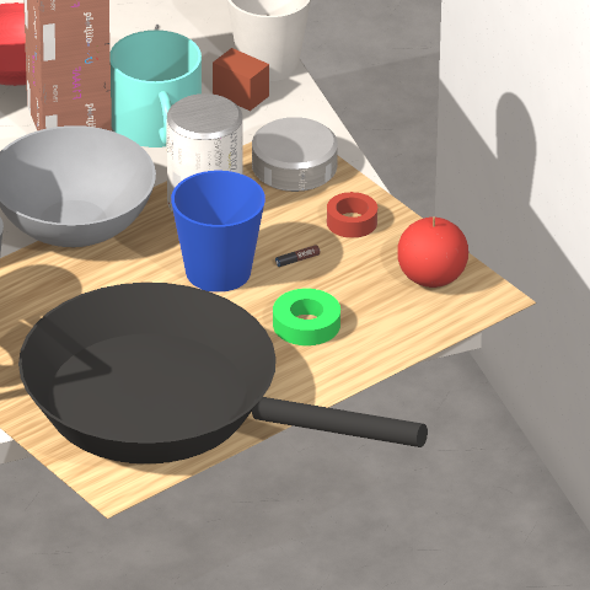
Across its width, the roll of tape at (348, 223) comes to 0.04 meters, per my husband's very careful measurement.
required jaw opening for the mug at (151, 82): 0.07 meters
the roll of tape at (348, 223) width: 0.04 meters
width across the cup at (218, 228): 0.06 meters
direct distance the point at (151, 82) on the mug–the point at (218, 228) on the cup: 0.22 meters
